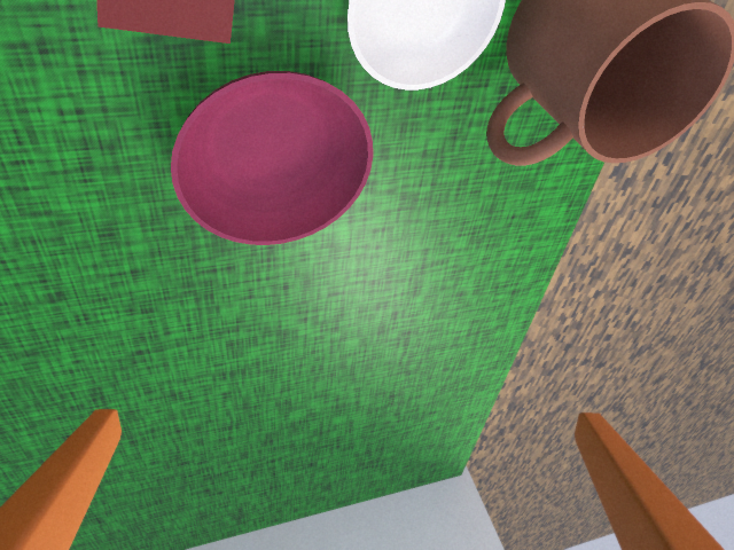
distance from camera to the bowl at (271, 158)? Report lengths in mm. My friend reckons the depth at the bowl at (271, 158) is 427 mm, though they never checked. Around 330 mm.
